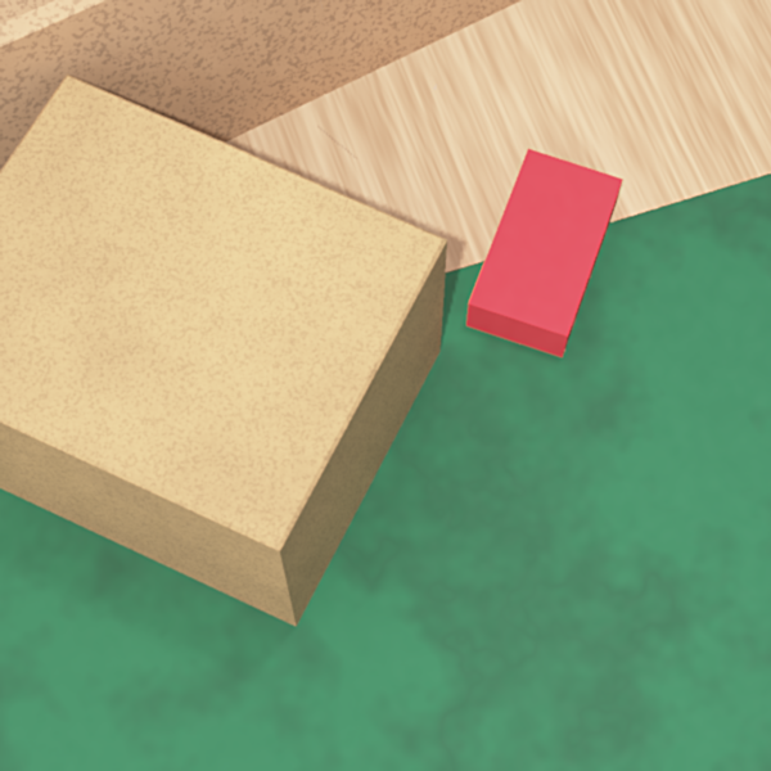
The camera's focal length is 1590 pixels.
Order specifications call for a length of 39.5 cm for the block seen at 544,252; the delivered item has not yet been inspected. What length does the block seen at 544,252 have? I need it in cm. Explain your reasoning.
Distance from the camera: about 40.4 cm
Edges: (512, 340), (573, 164)
Size in the image = sqrt((573 - 512)^2 + (340 - 164)^2) = 186 px
Physical size = distance from the camera * size in the image / focal length = 40.4 * 186 / 1590 = 4.7 cm
